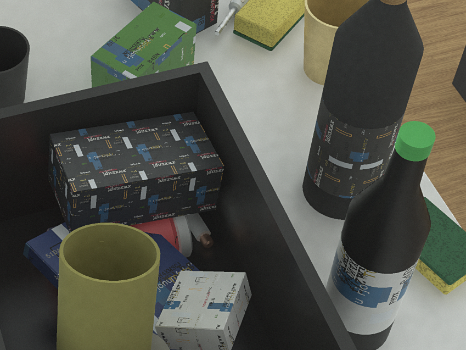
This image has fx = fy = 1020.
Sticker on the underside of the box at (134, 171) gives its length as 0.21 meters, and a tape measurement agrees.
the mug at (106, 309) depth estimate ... 1 meter
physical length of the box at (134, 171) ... 0.21 meters
